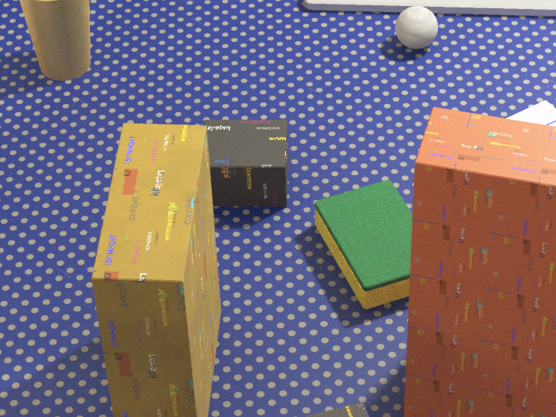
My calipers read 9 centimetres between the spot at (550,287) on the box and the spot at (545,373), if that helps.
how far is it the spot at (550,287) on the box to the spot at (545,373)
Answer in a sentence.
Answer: The 3D distance between the spot at (550,287) on the box and the spot at (545,373) comes to 9 centimetres.
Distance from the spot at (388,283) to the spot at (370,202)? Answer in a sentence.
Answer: The spot at (370,202) and the spot at (388,283) are 9.2 centimetres apart.
